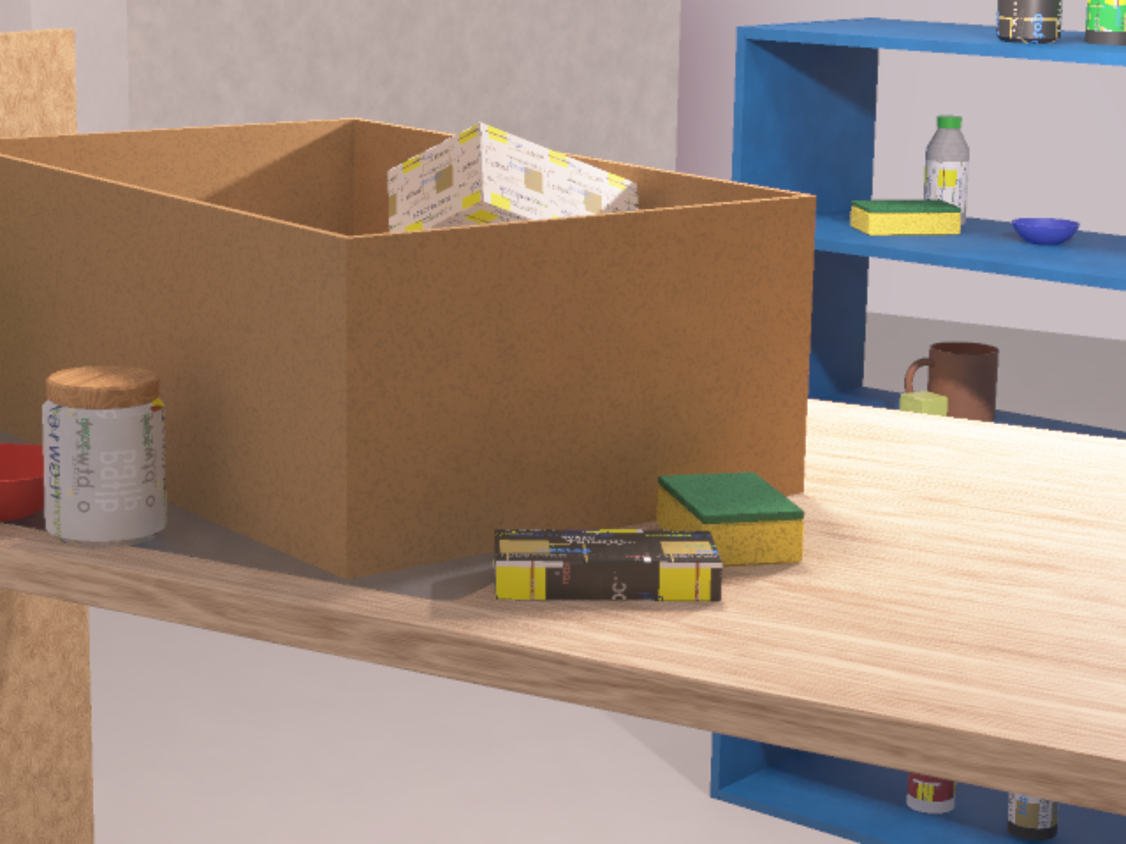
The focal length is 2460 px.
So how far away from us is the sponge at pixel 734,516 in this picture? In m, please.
1.61 meters.

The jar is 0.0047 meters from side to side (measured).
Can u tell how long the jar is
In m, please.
0.12 meters.

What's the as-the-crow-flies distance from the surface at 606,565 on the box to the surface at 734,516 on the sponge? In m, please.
0.12 meters.

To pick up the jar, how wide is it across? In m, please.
About 0.08 meters, going by the photo. Is 0.0047 meters a typo?

